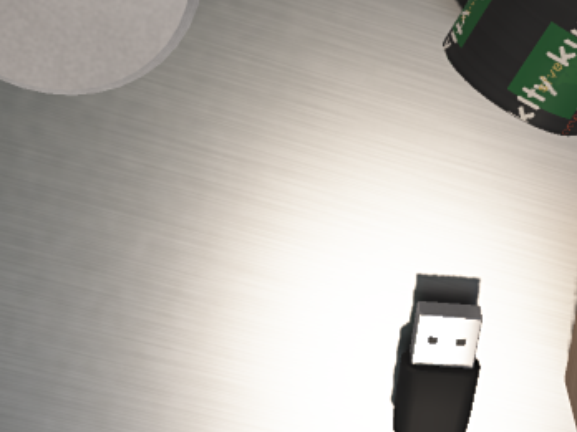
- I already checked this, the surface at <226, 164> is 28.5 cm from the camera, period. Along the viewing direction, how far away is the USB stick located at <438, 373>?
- The camera is 30.3 cm from the USB stick located at <438, 373>.
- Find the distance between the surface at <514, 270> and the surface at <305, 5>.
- Straight line: 8.9 cm.
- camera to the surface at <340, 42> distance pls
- The camera is 26.7 cm from the surface at <340, 42>.
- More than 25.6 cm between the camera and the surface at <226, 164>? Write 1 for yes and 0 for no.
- 1
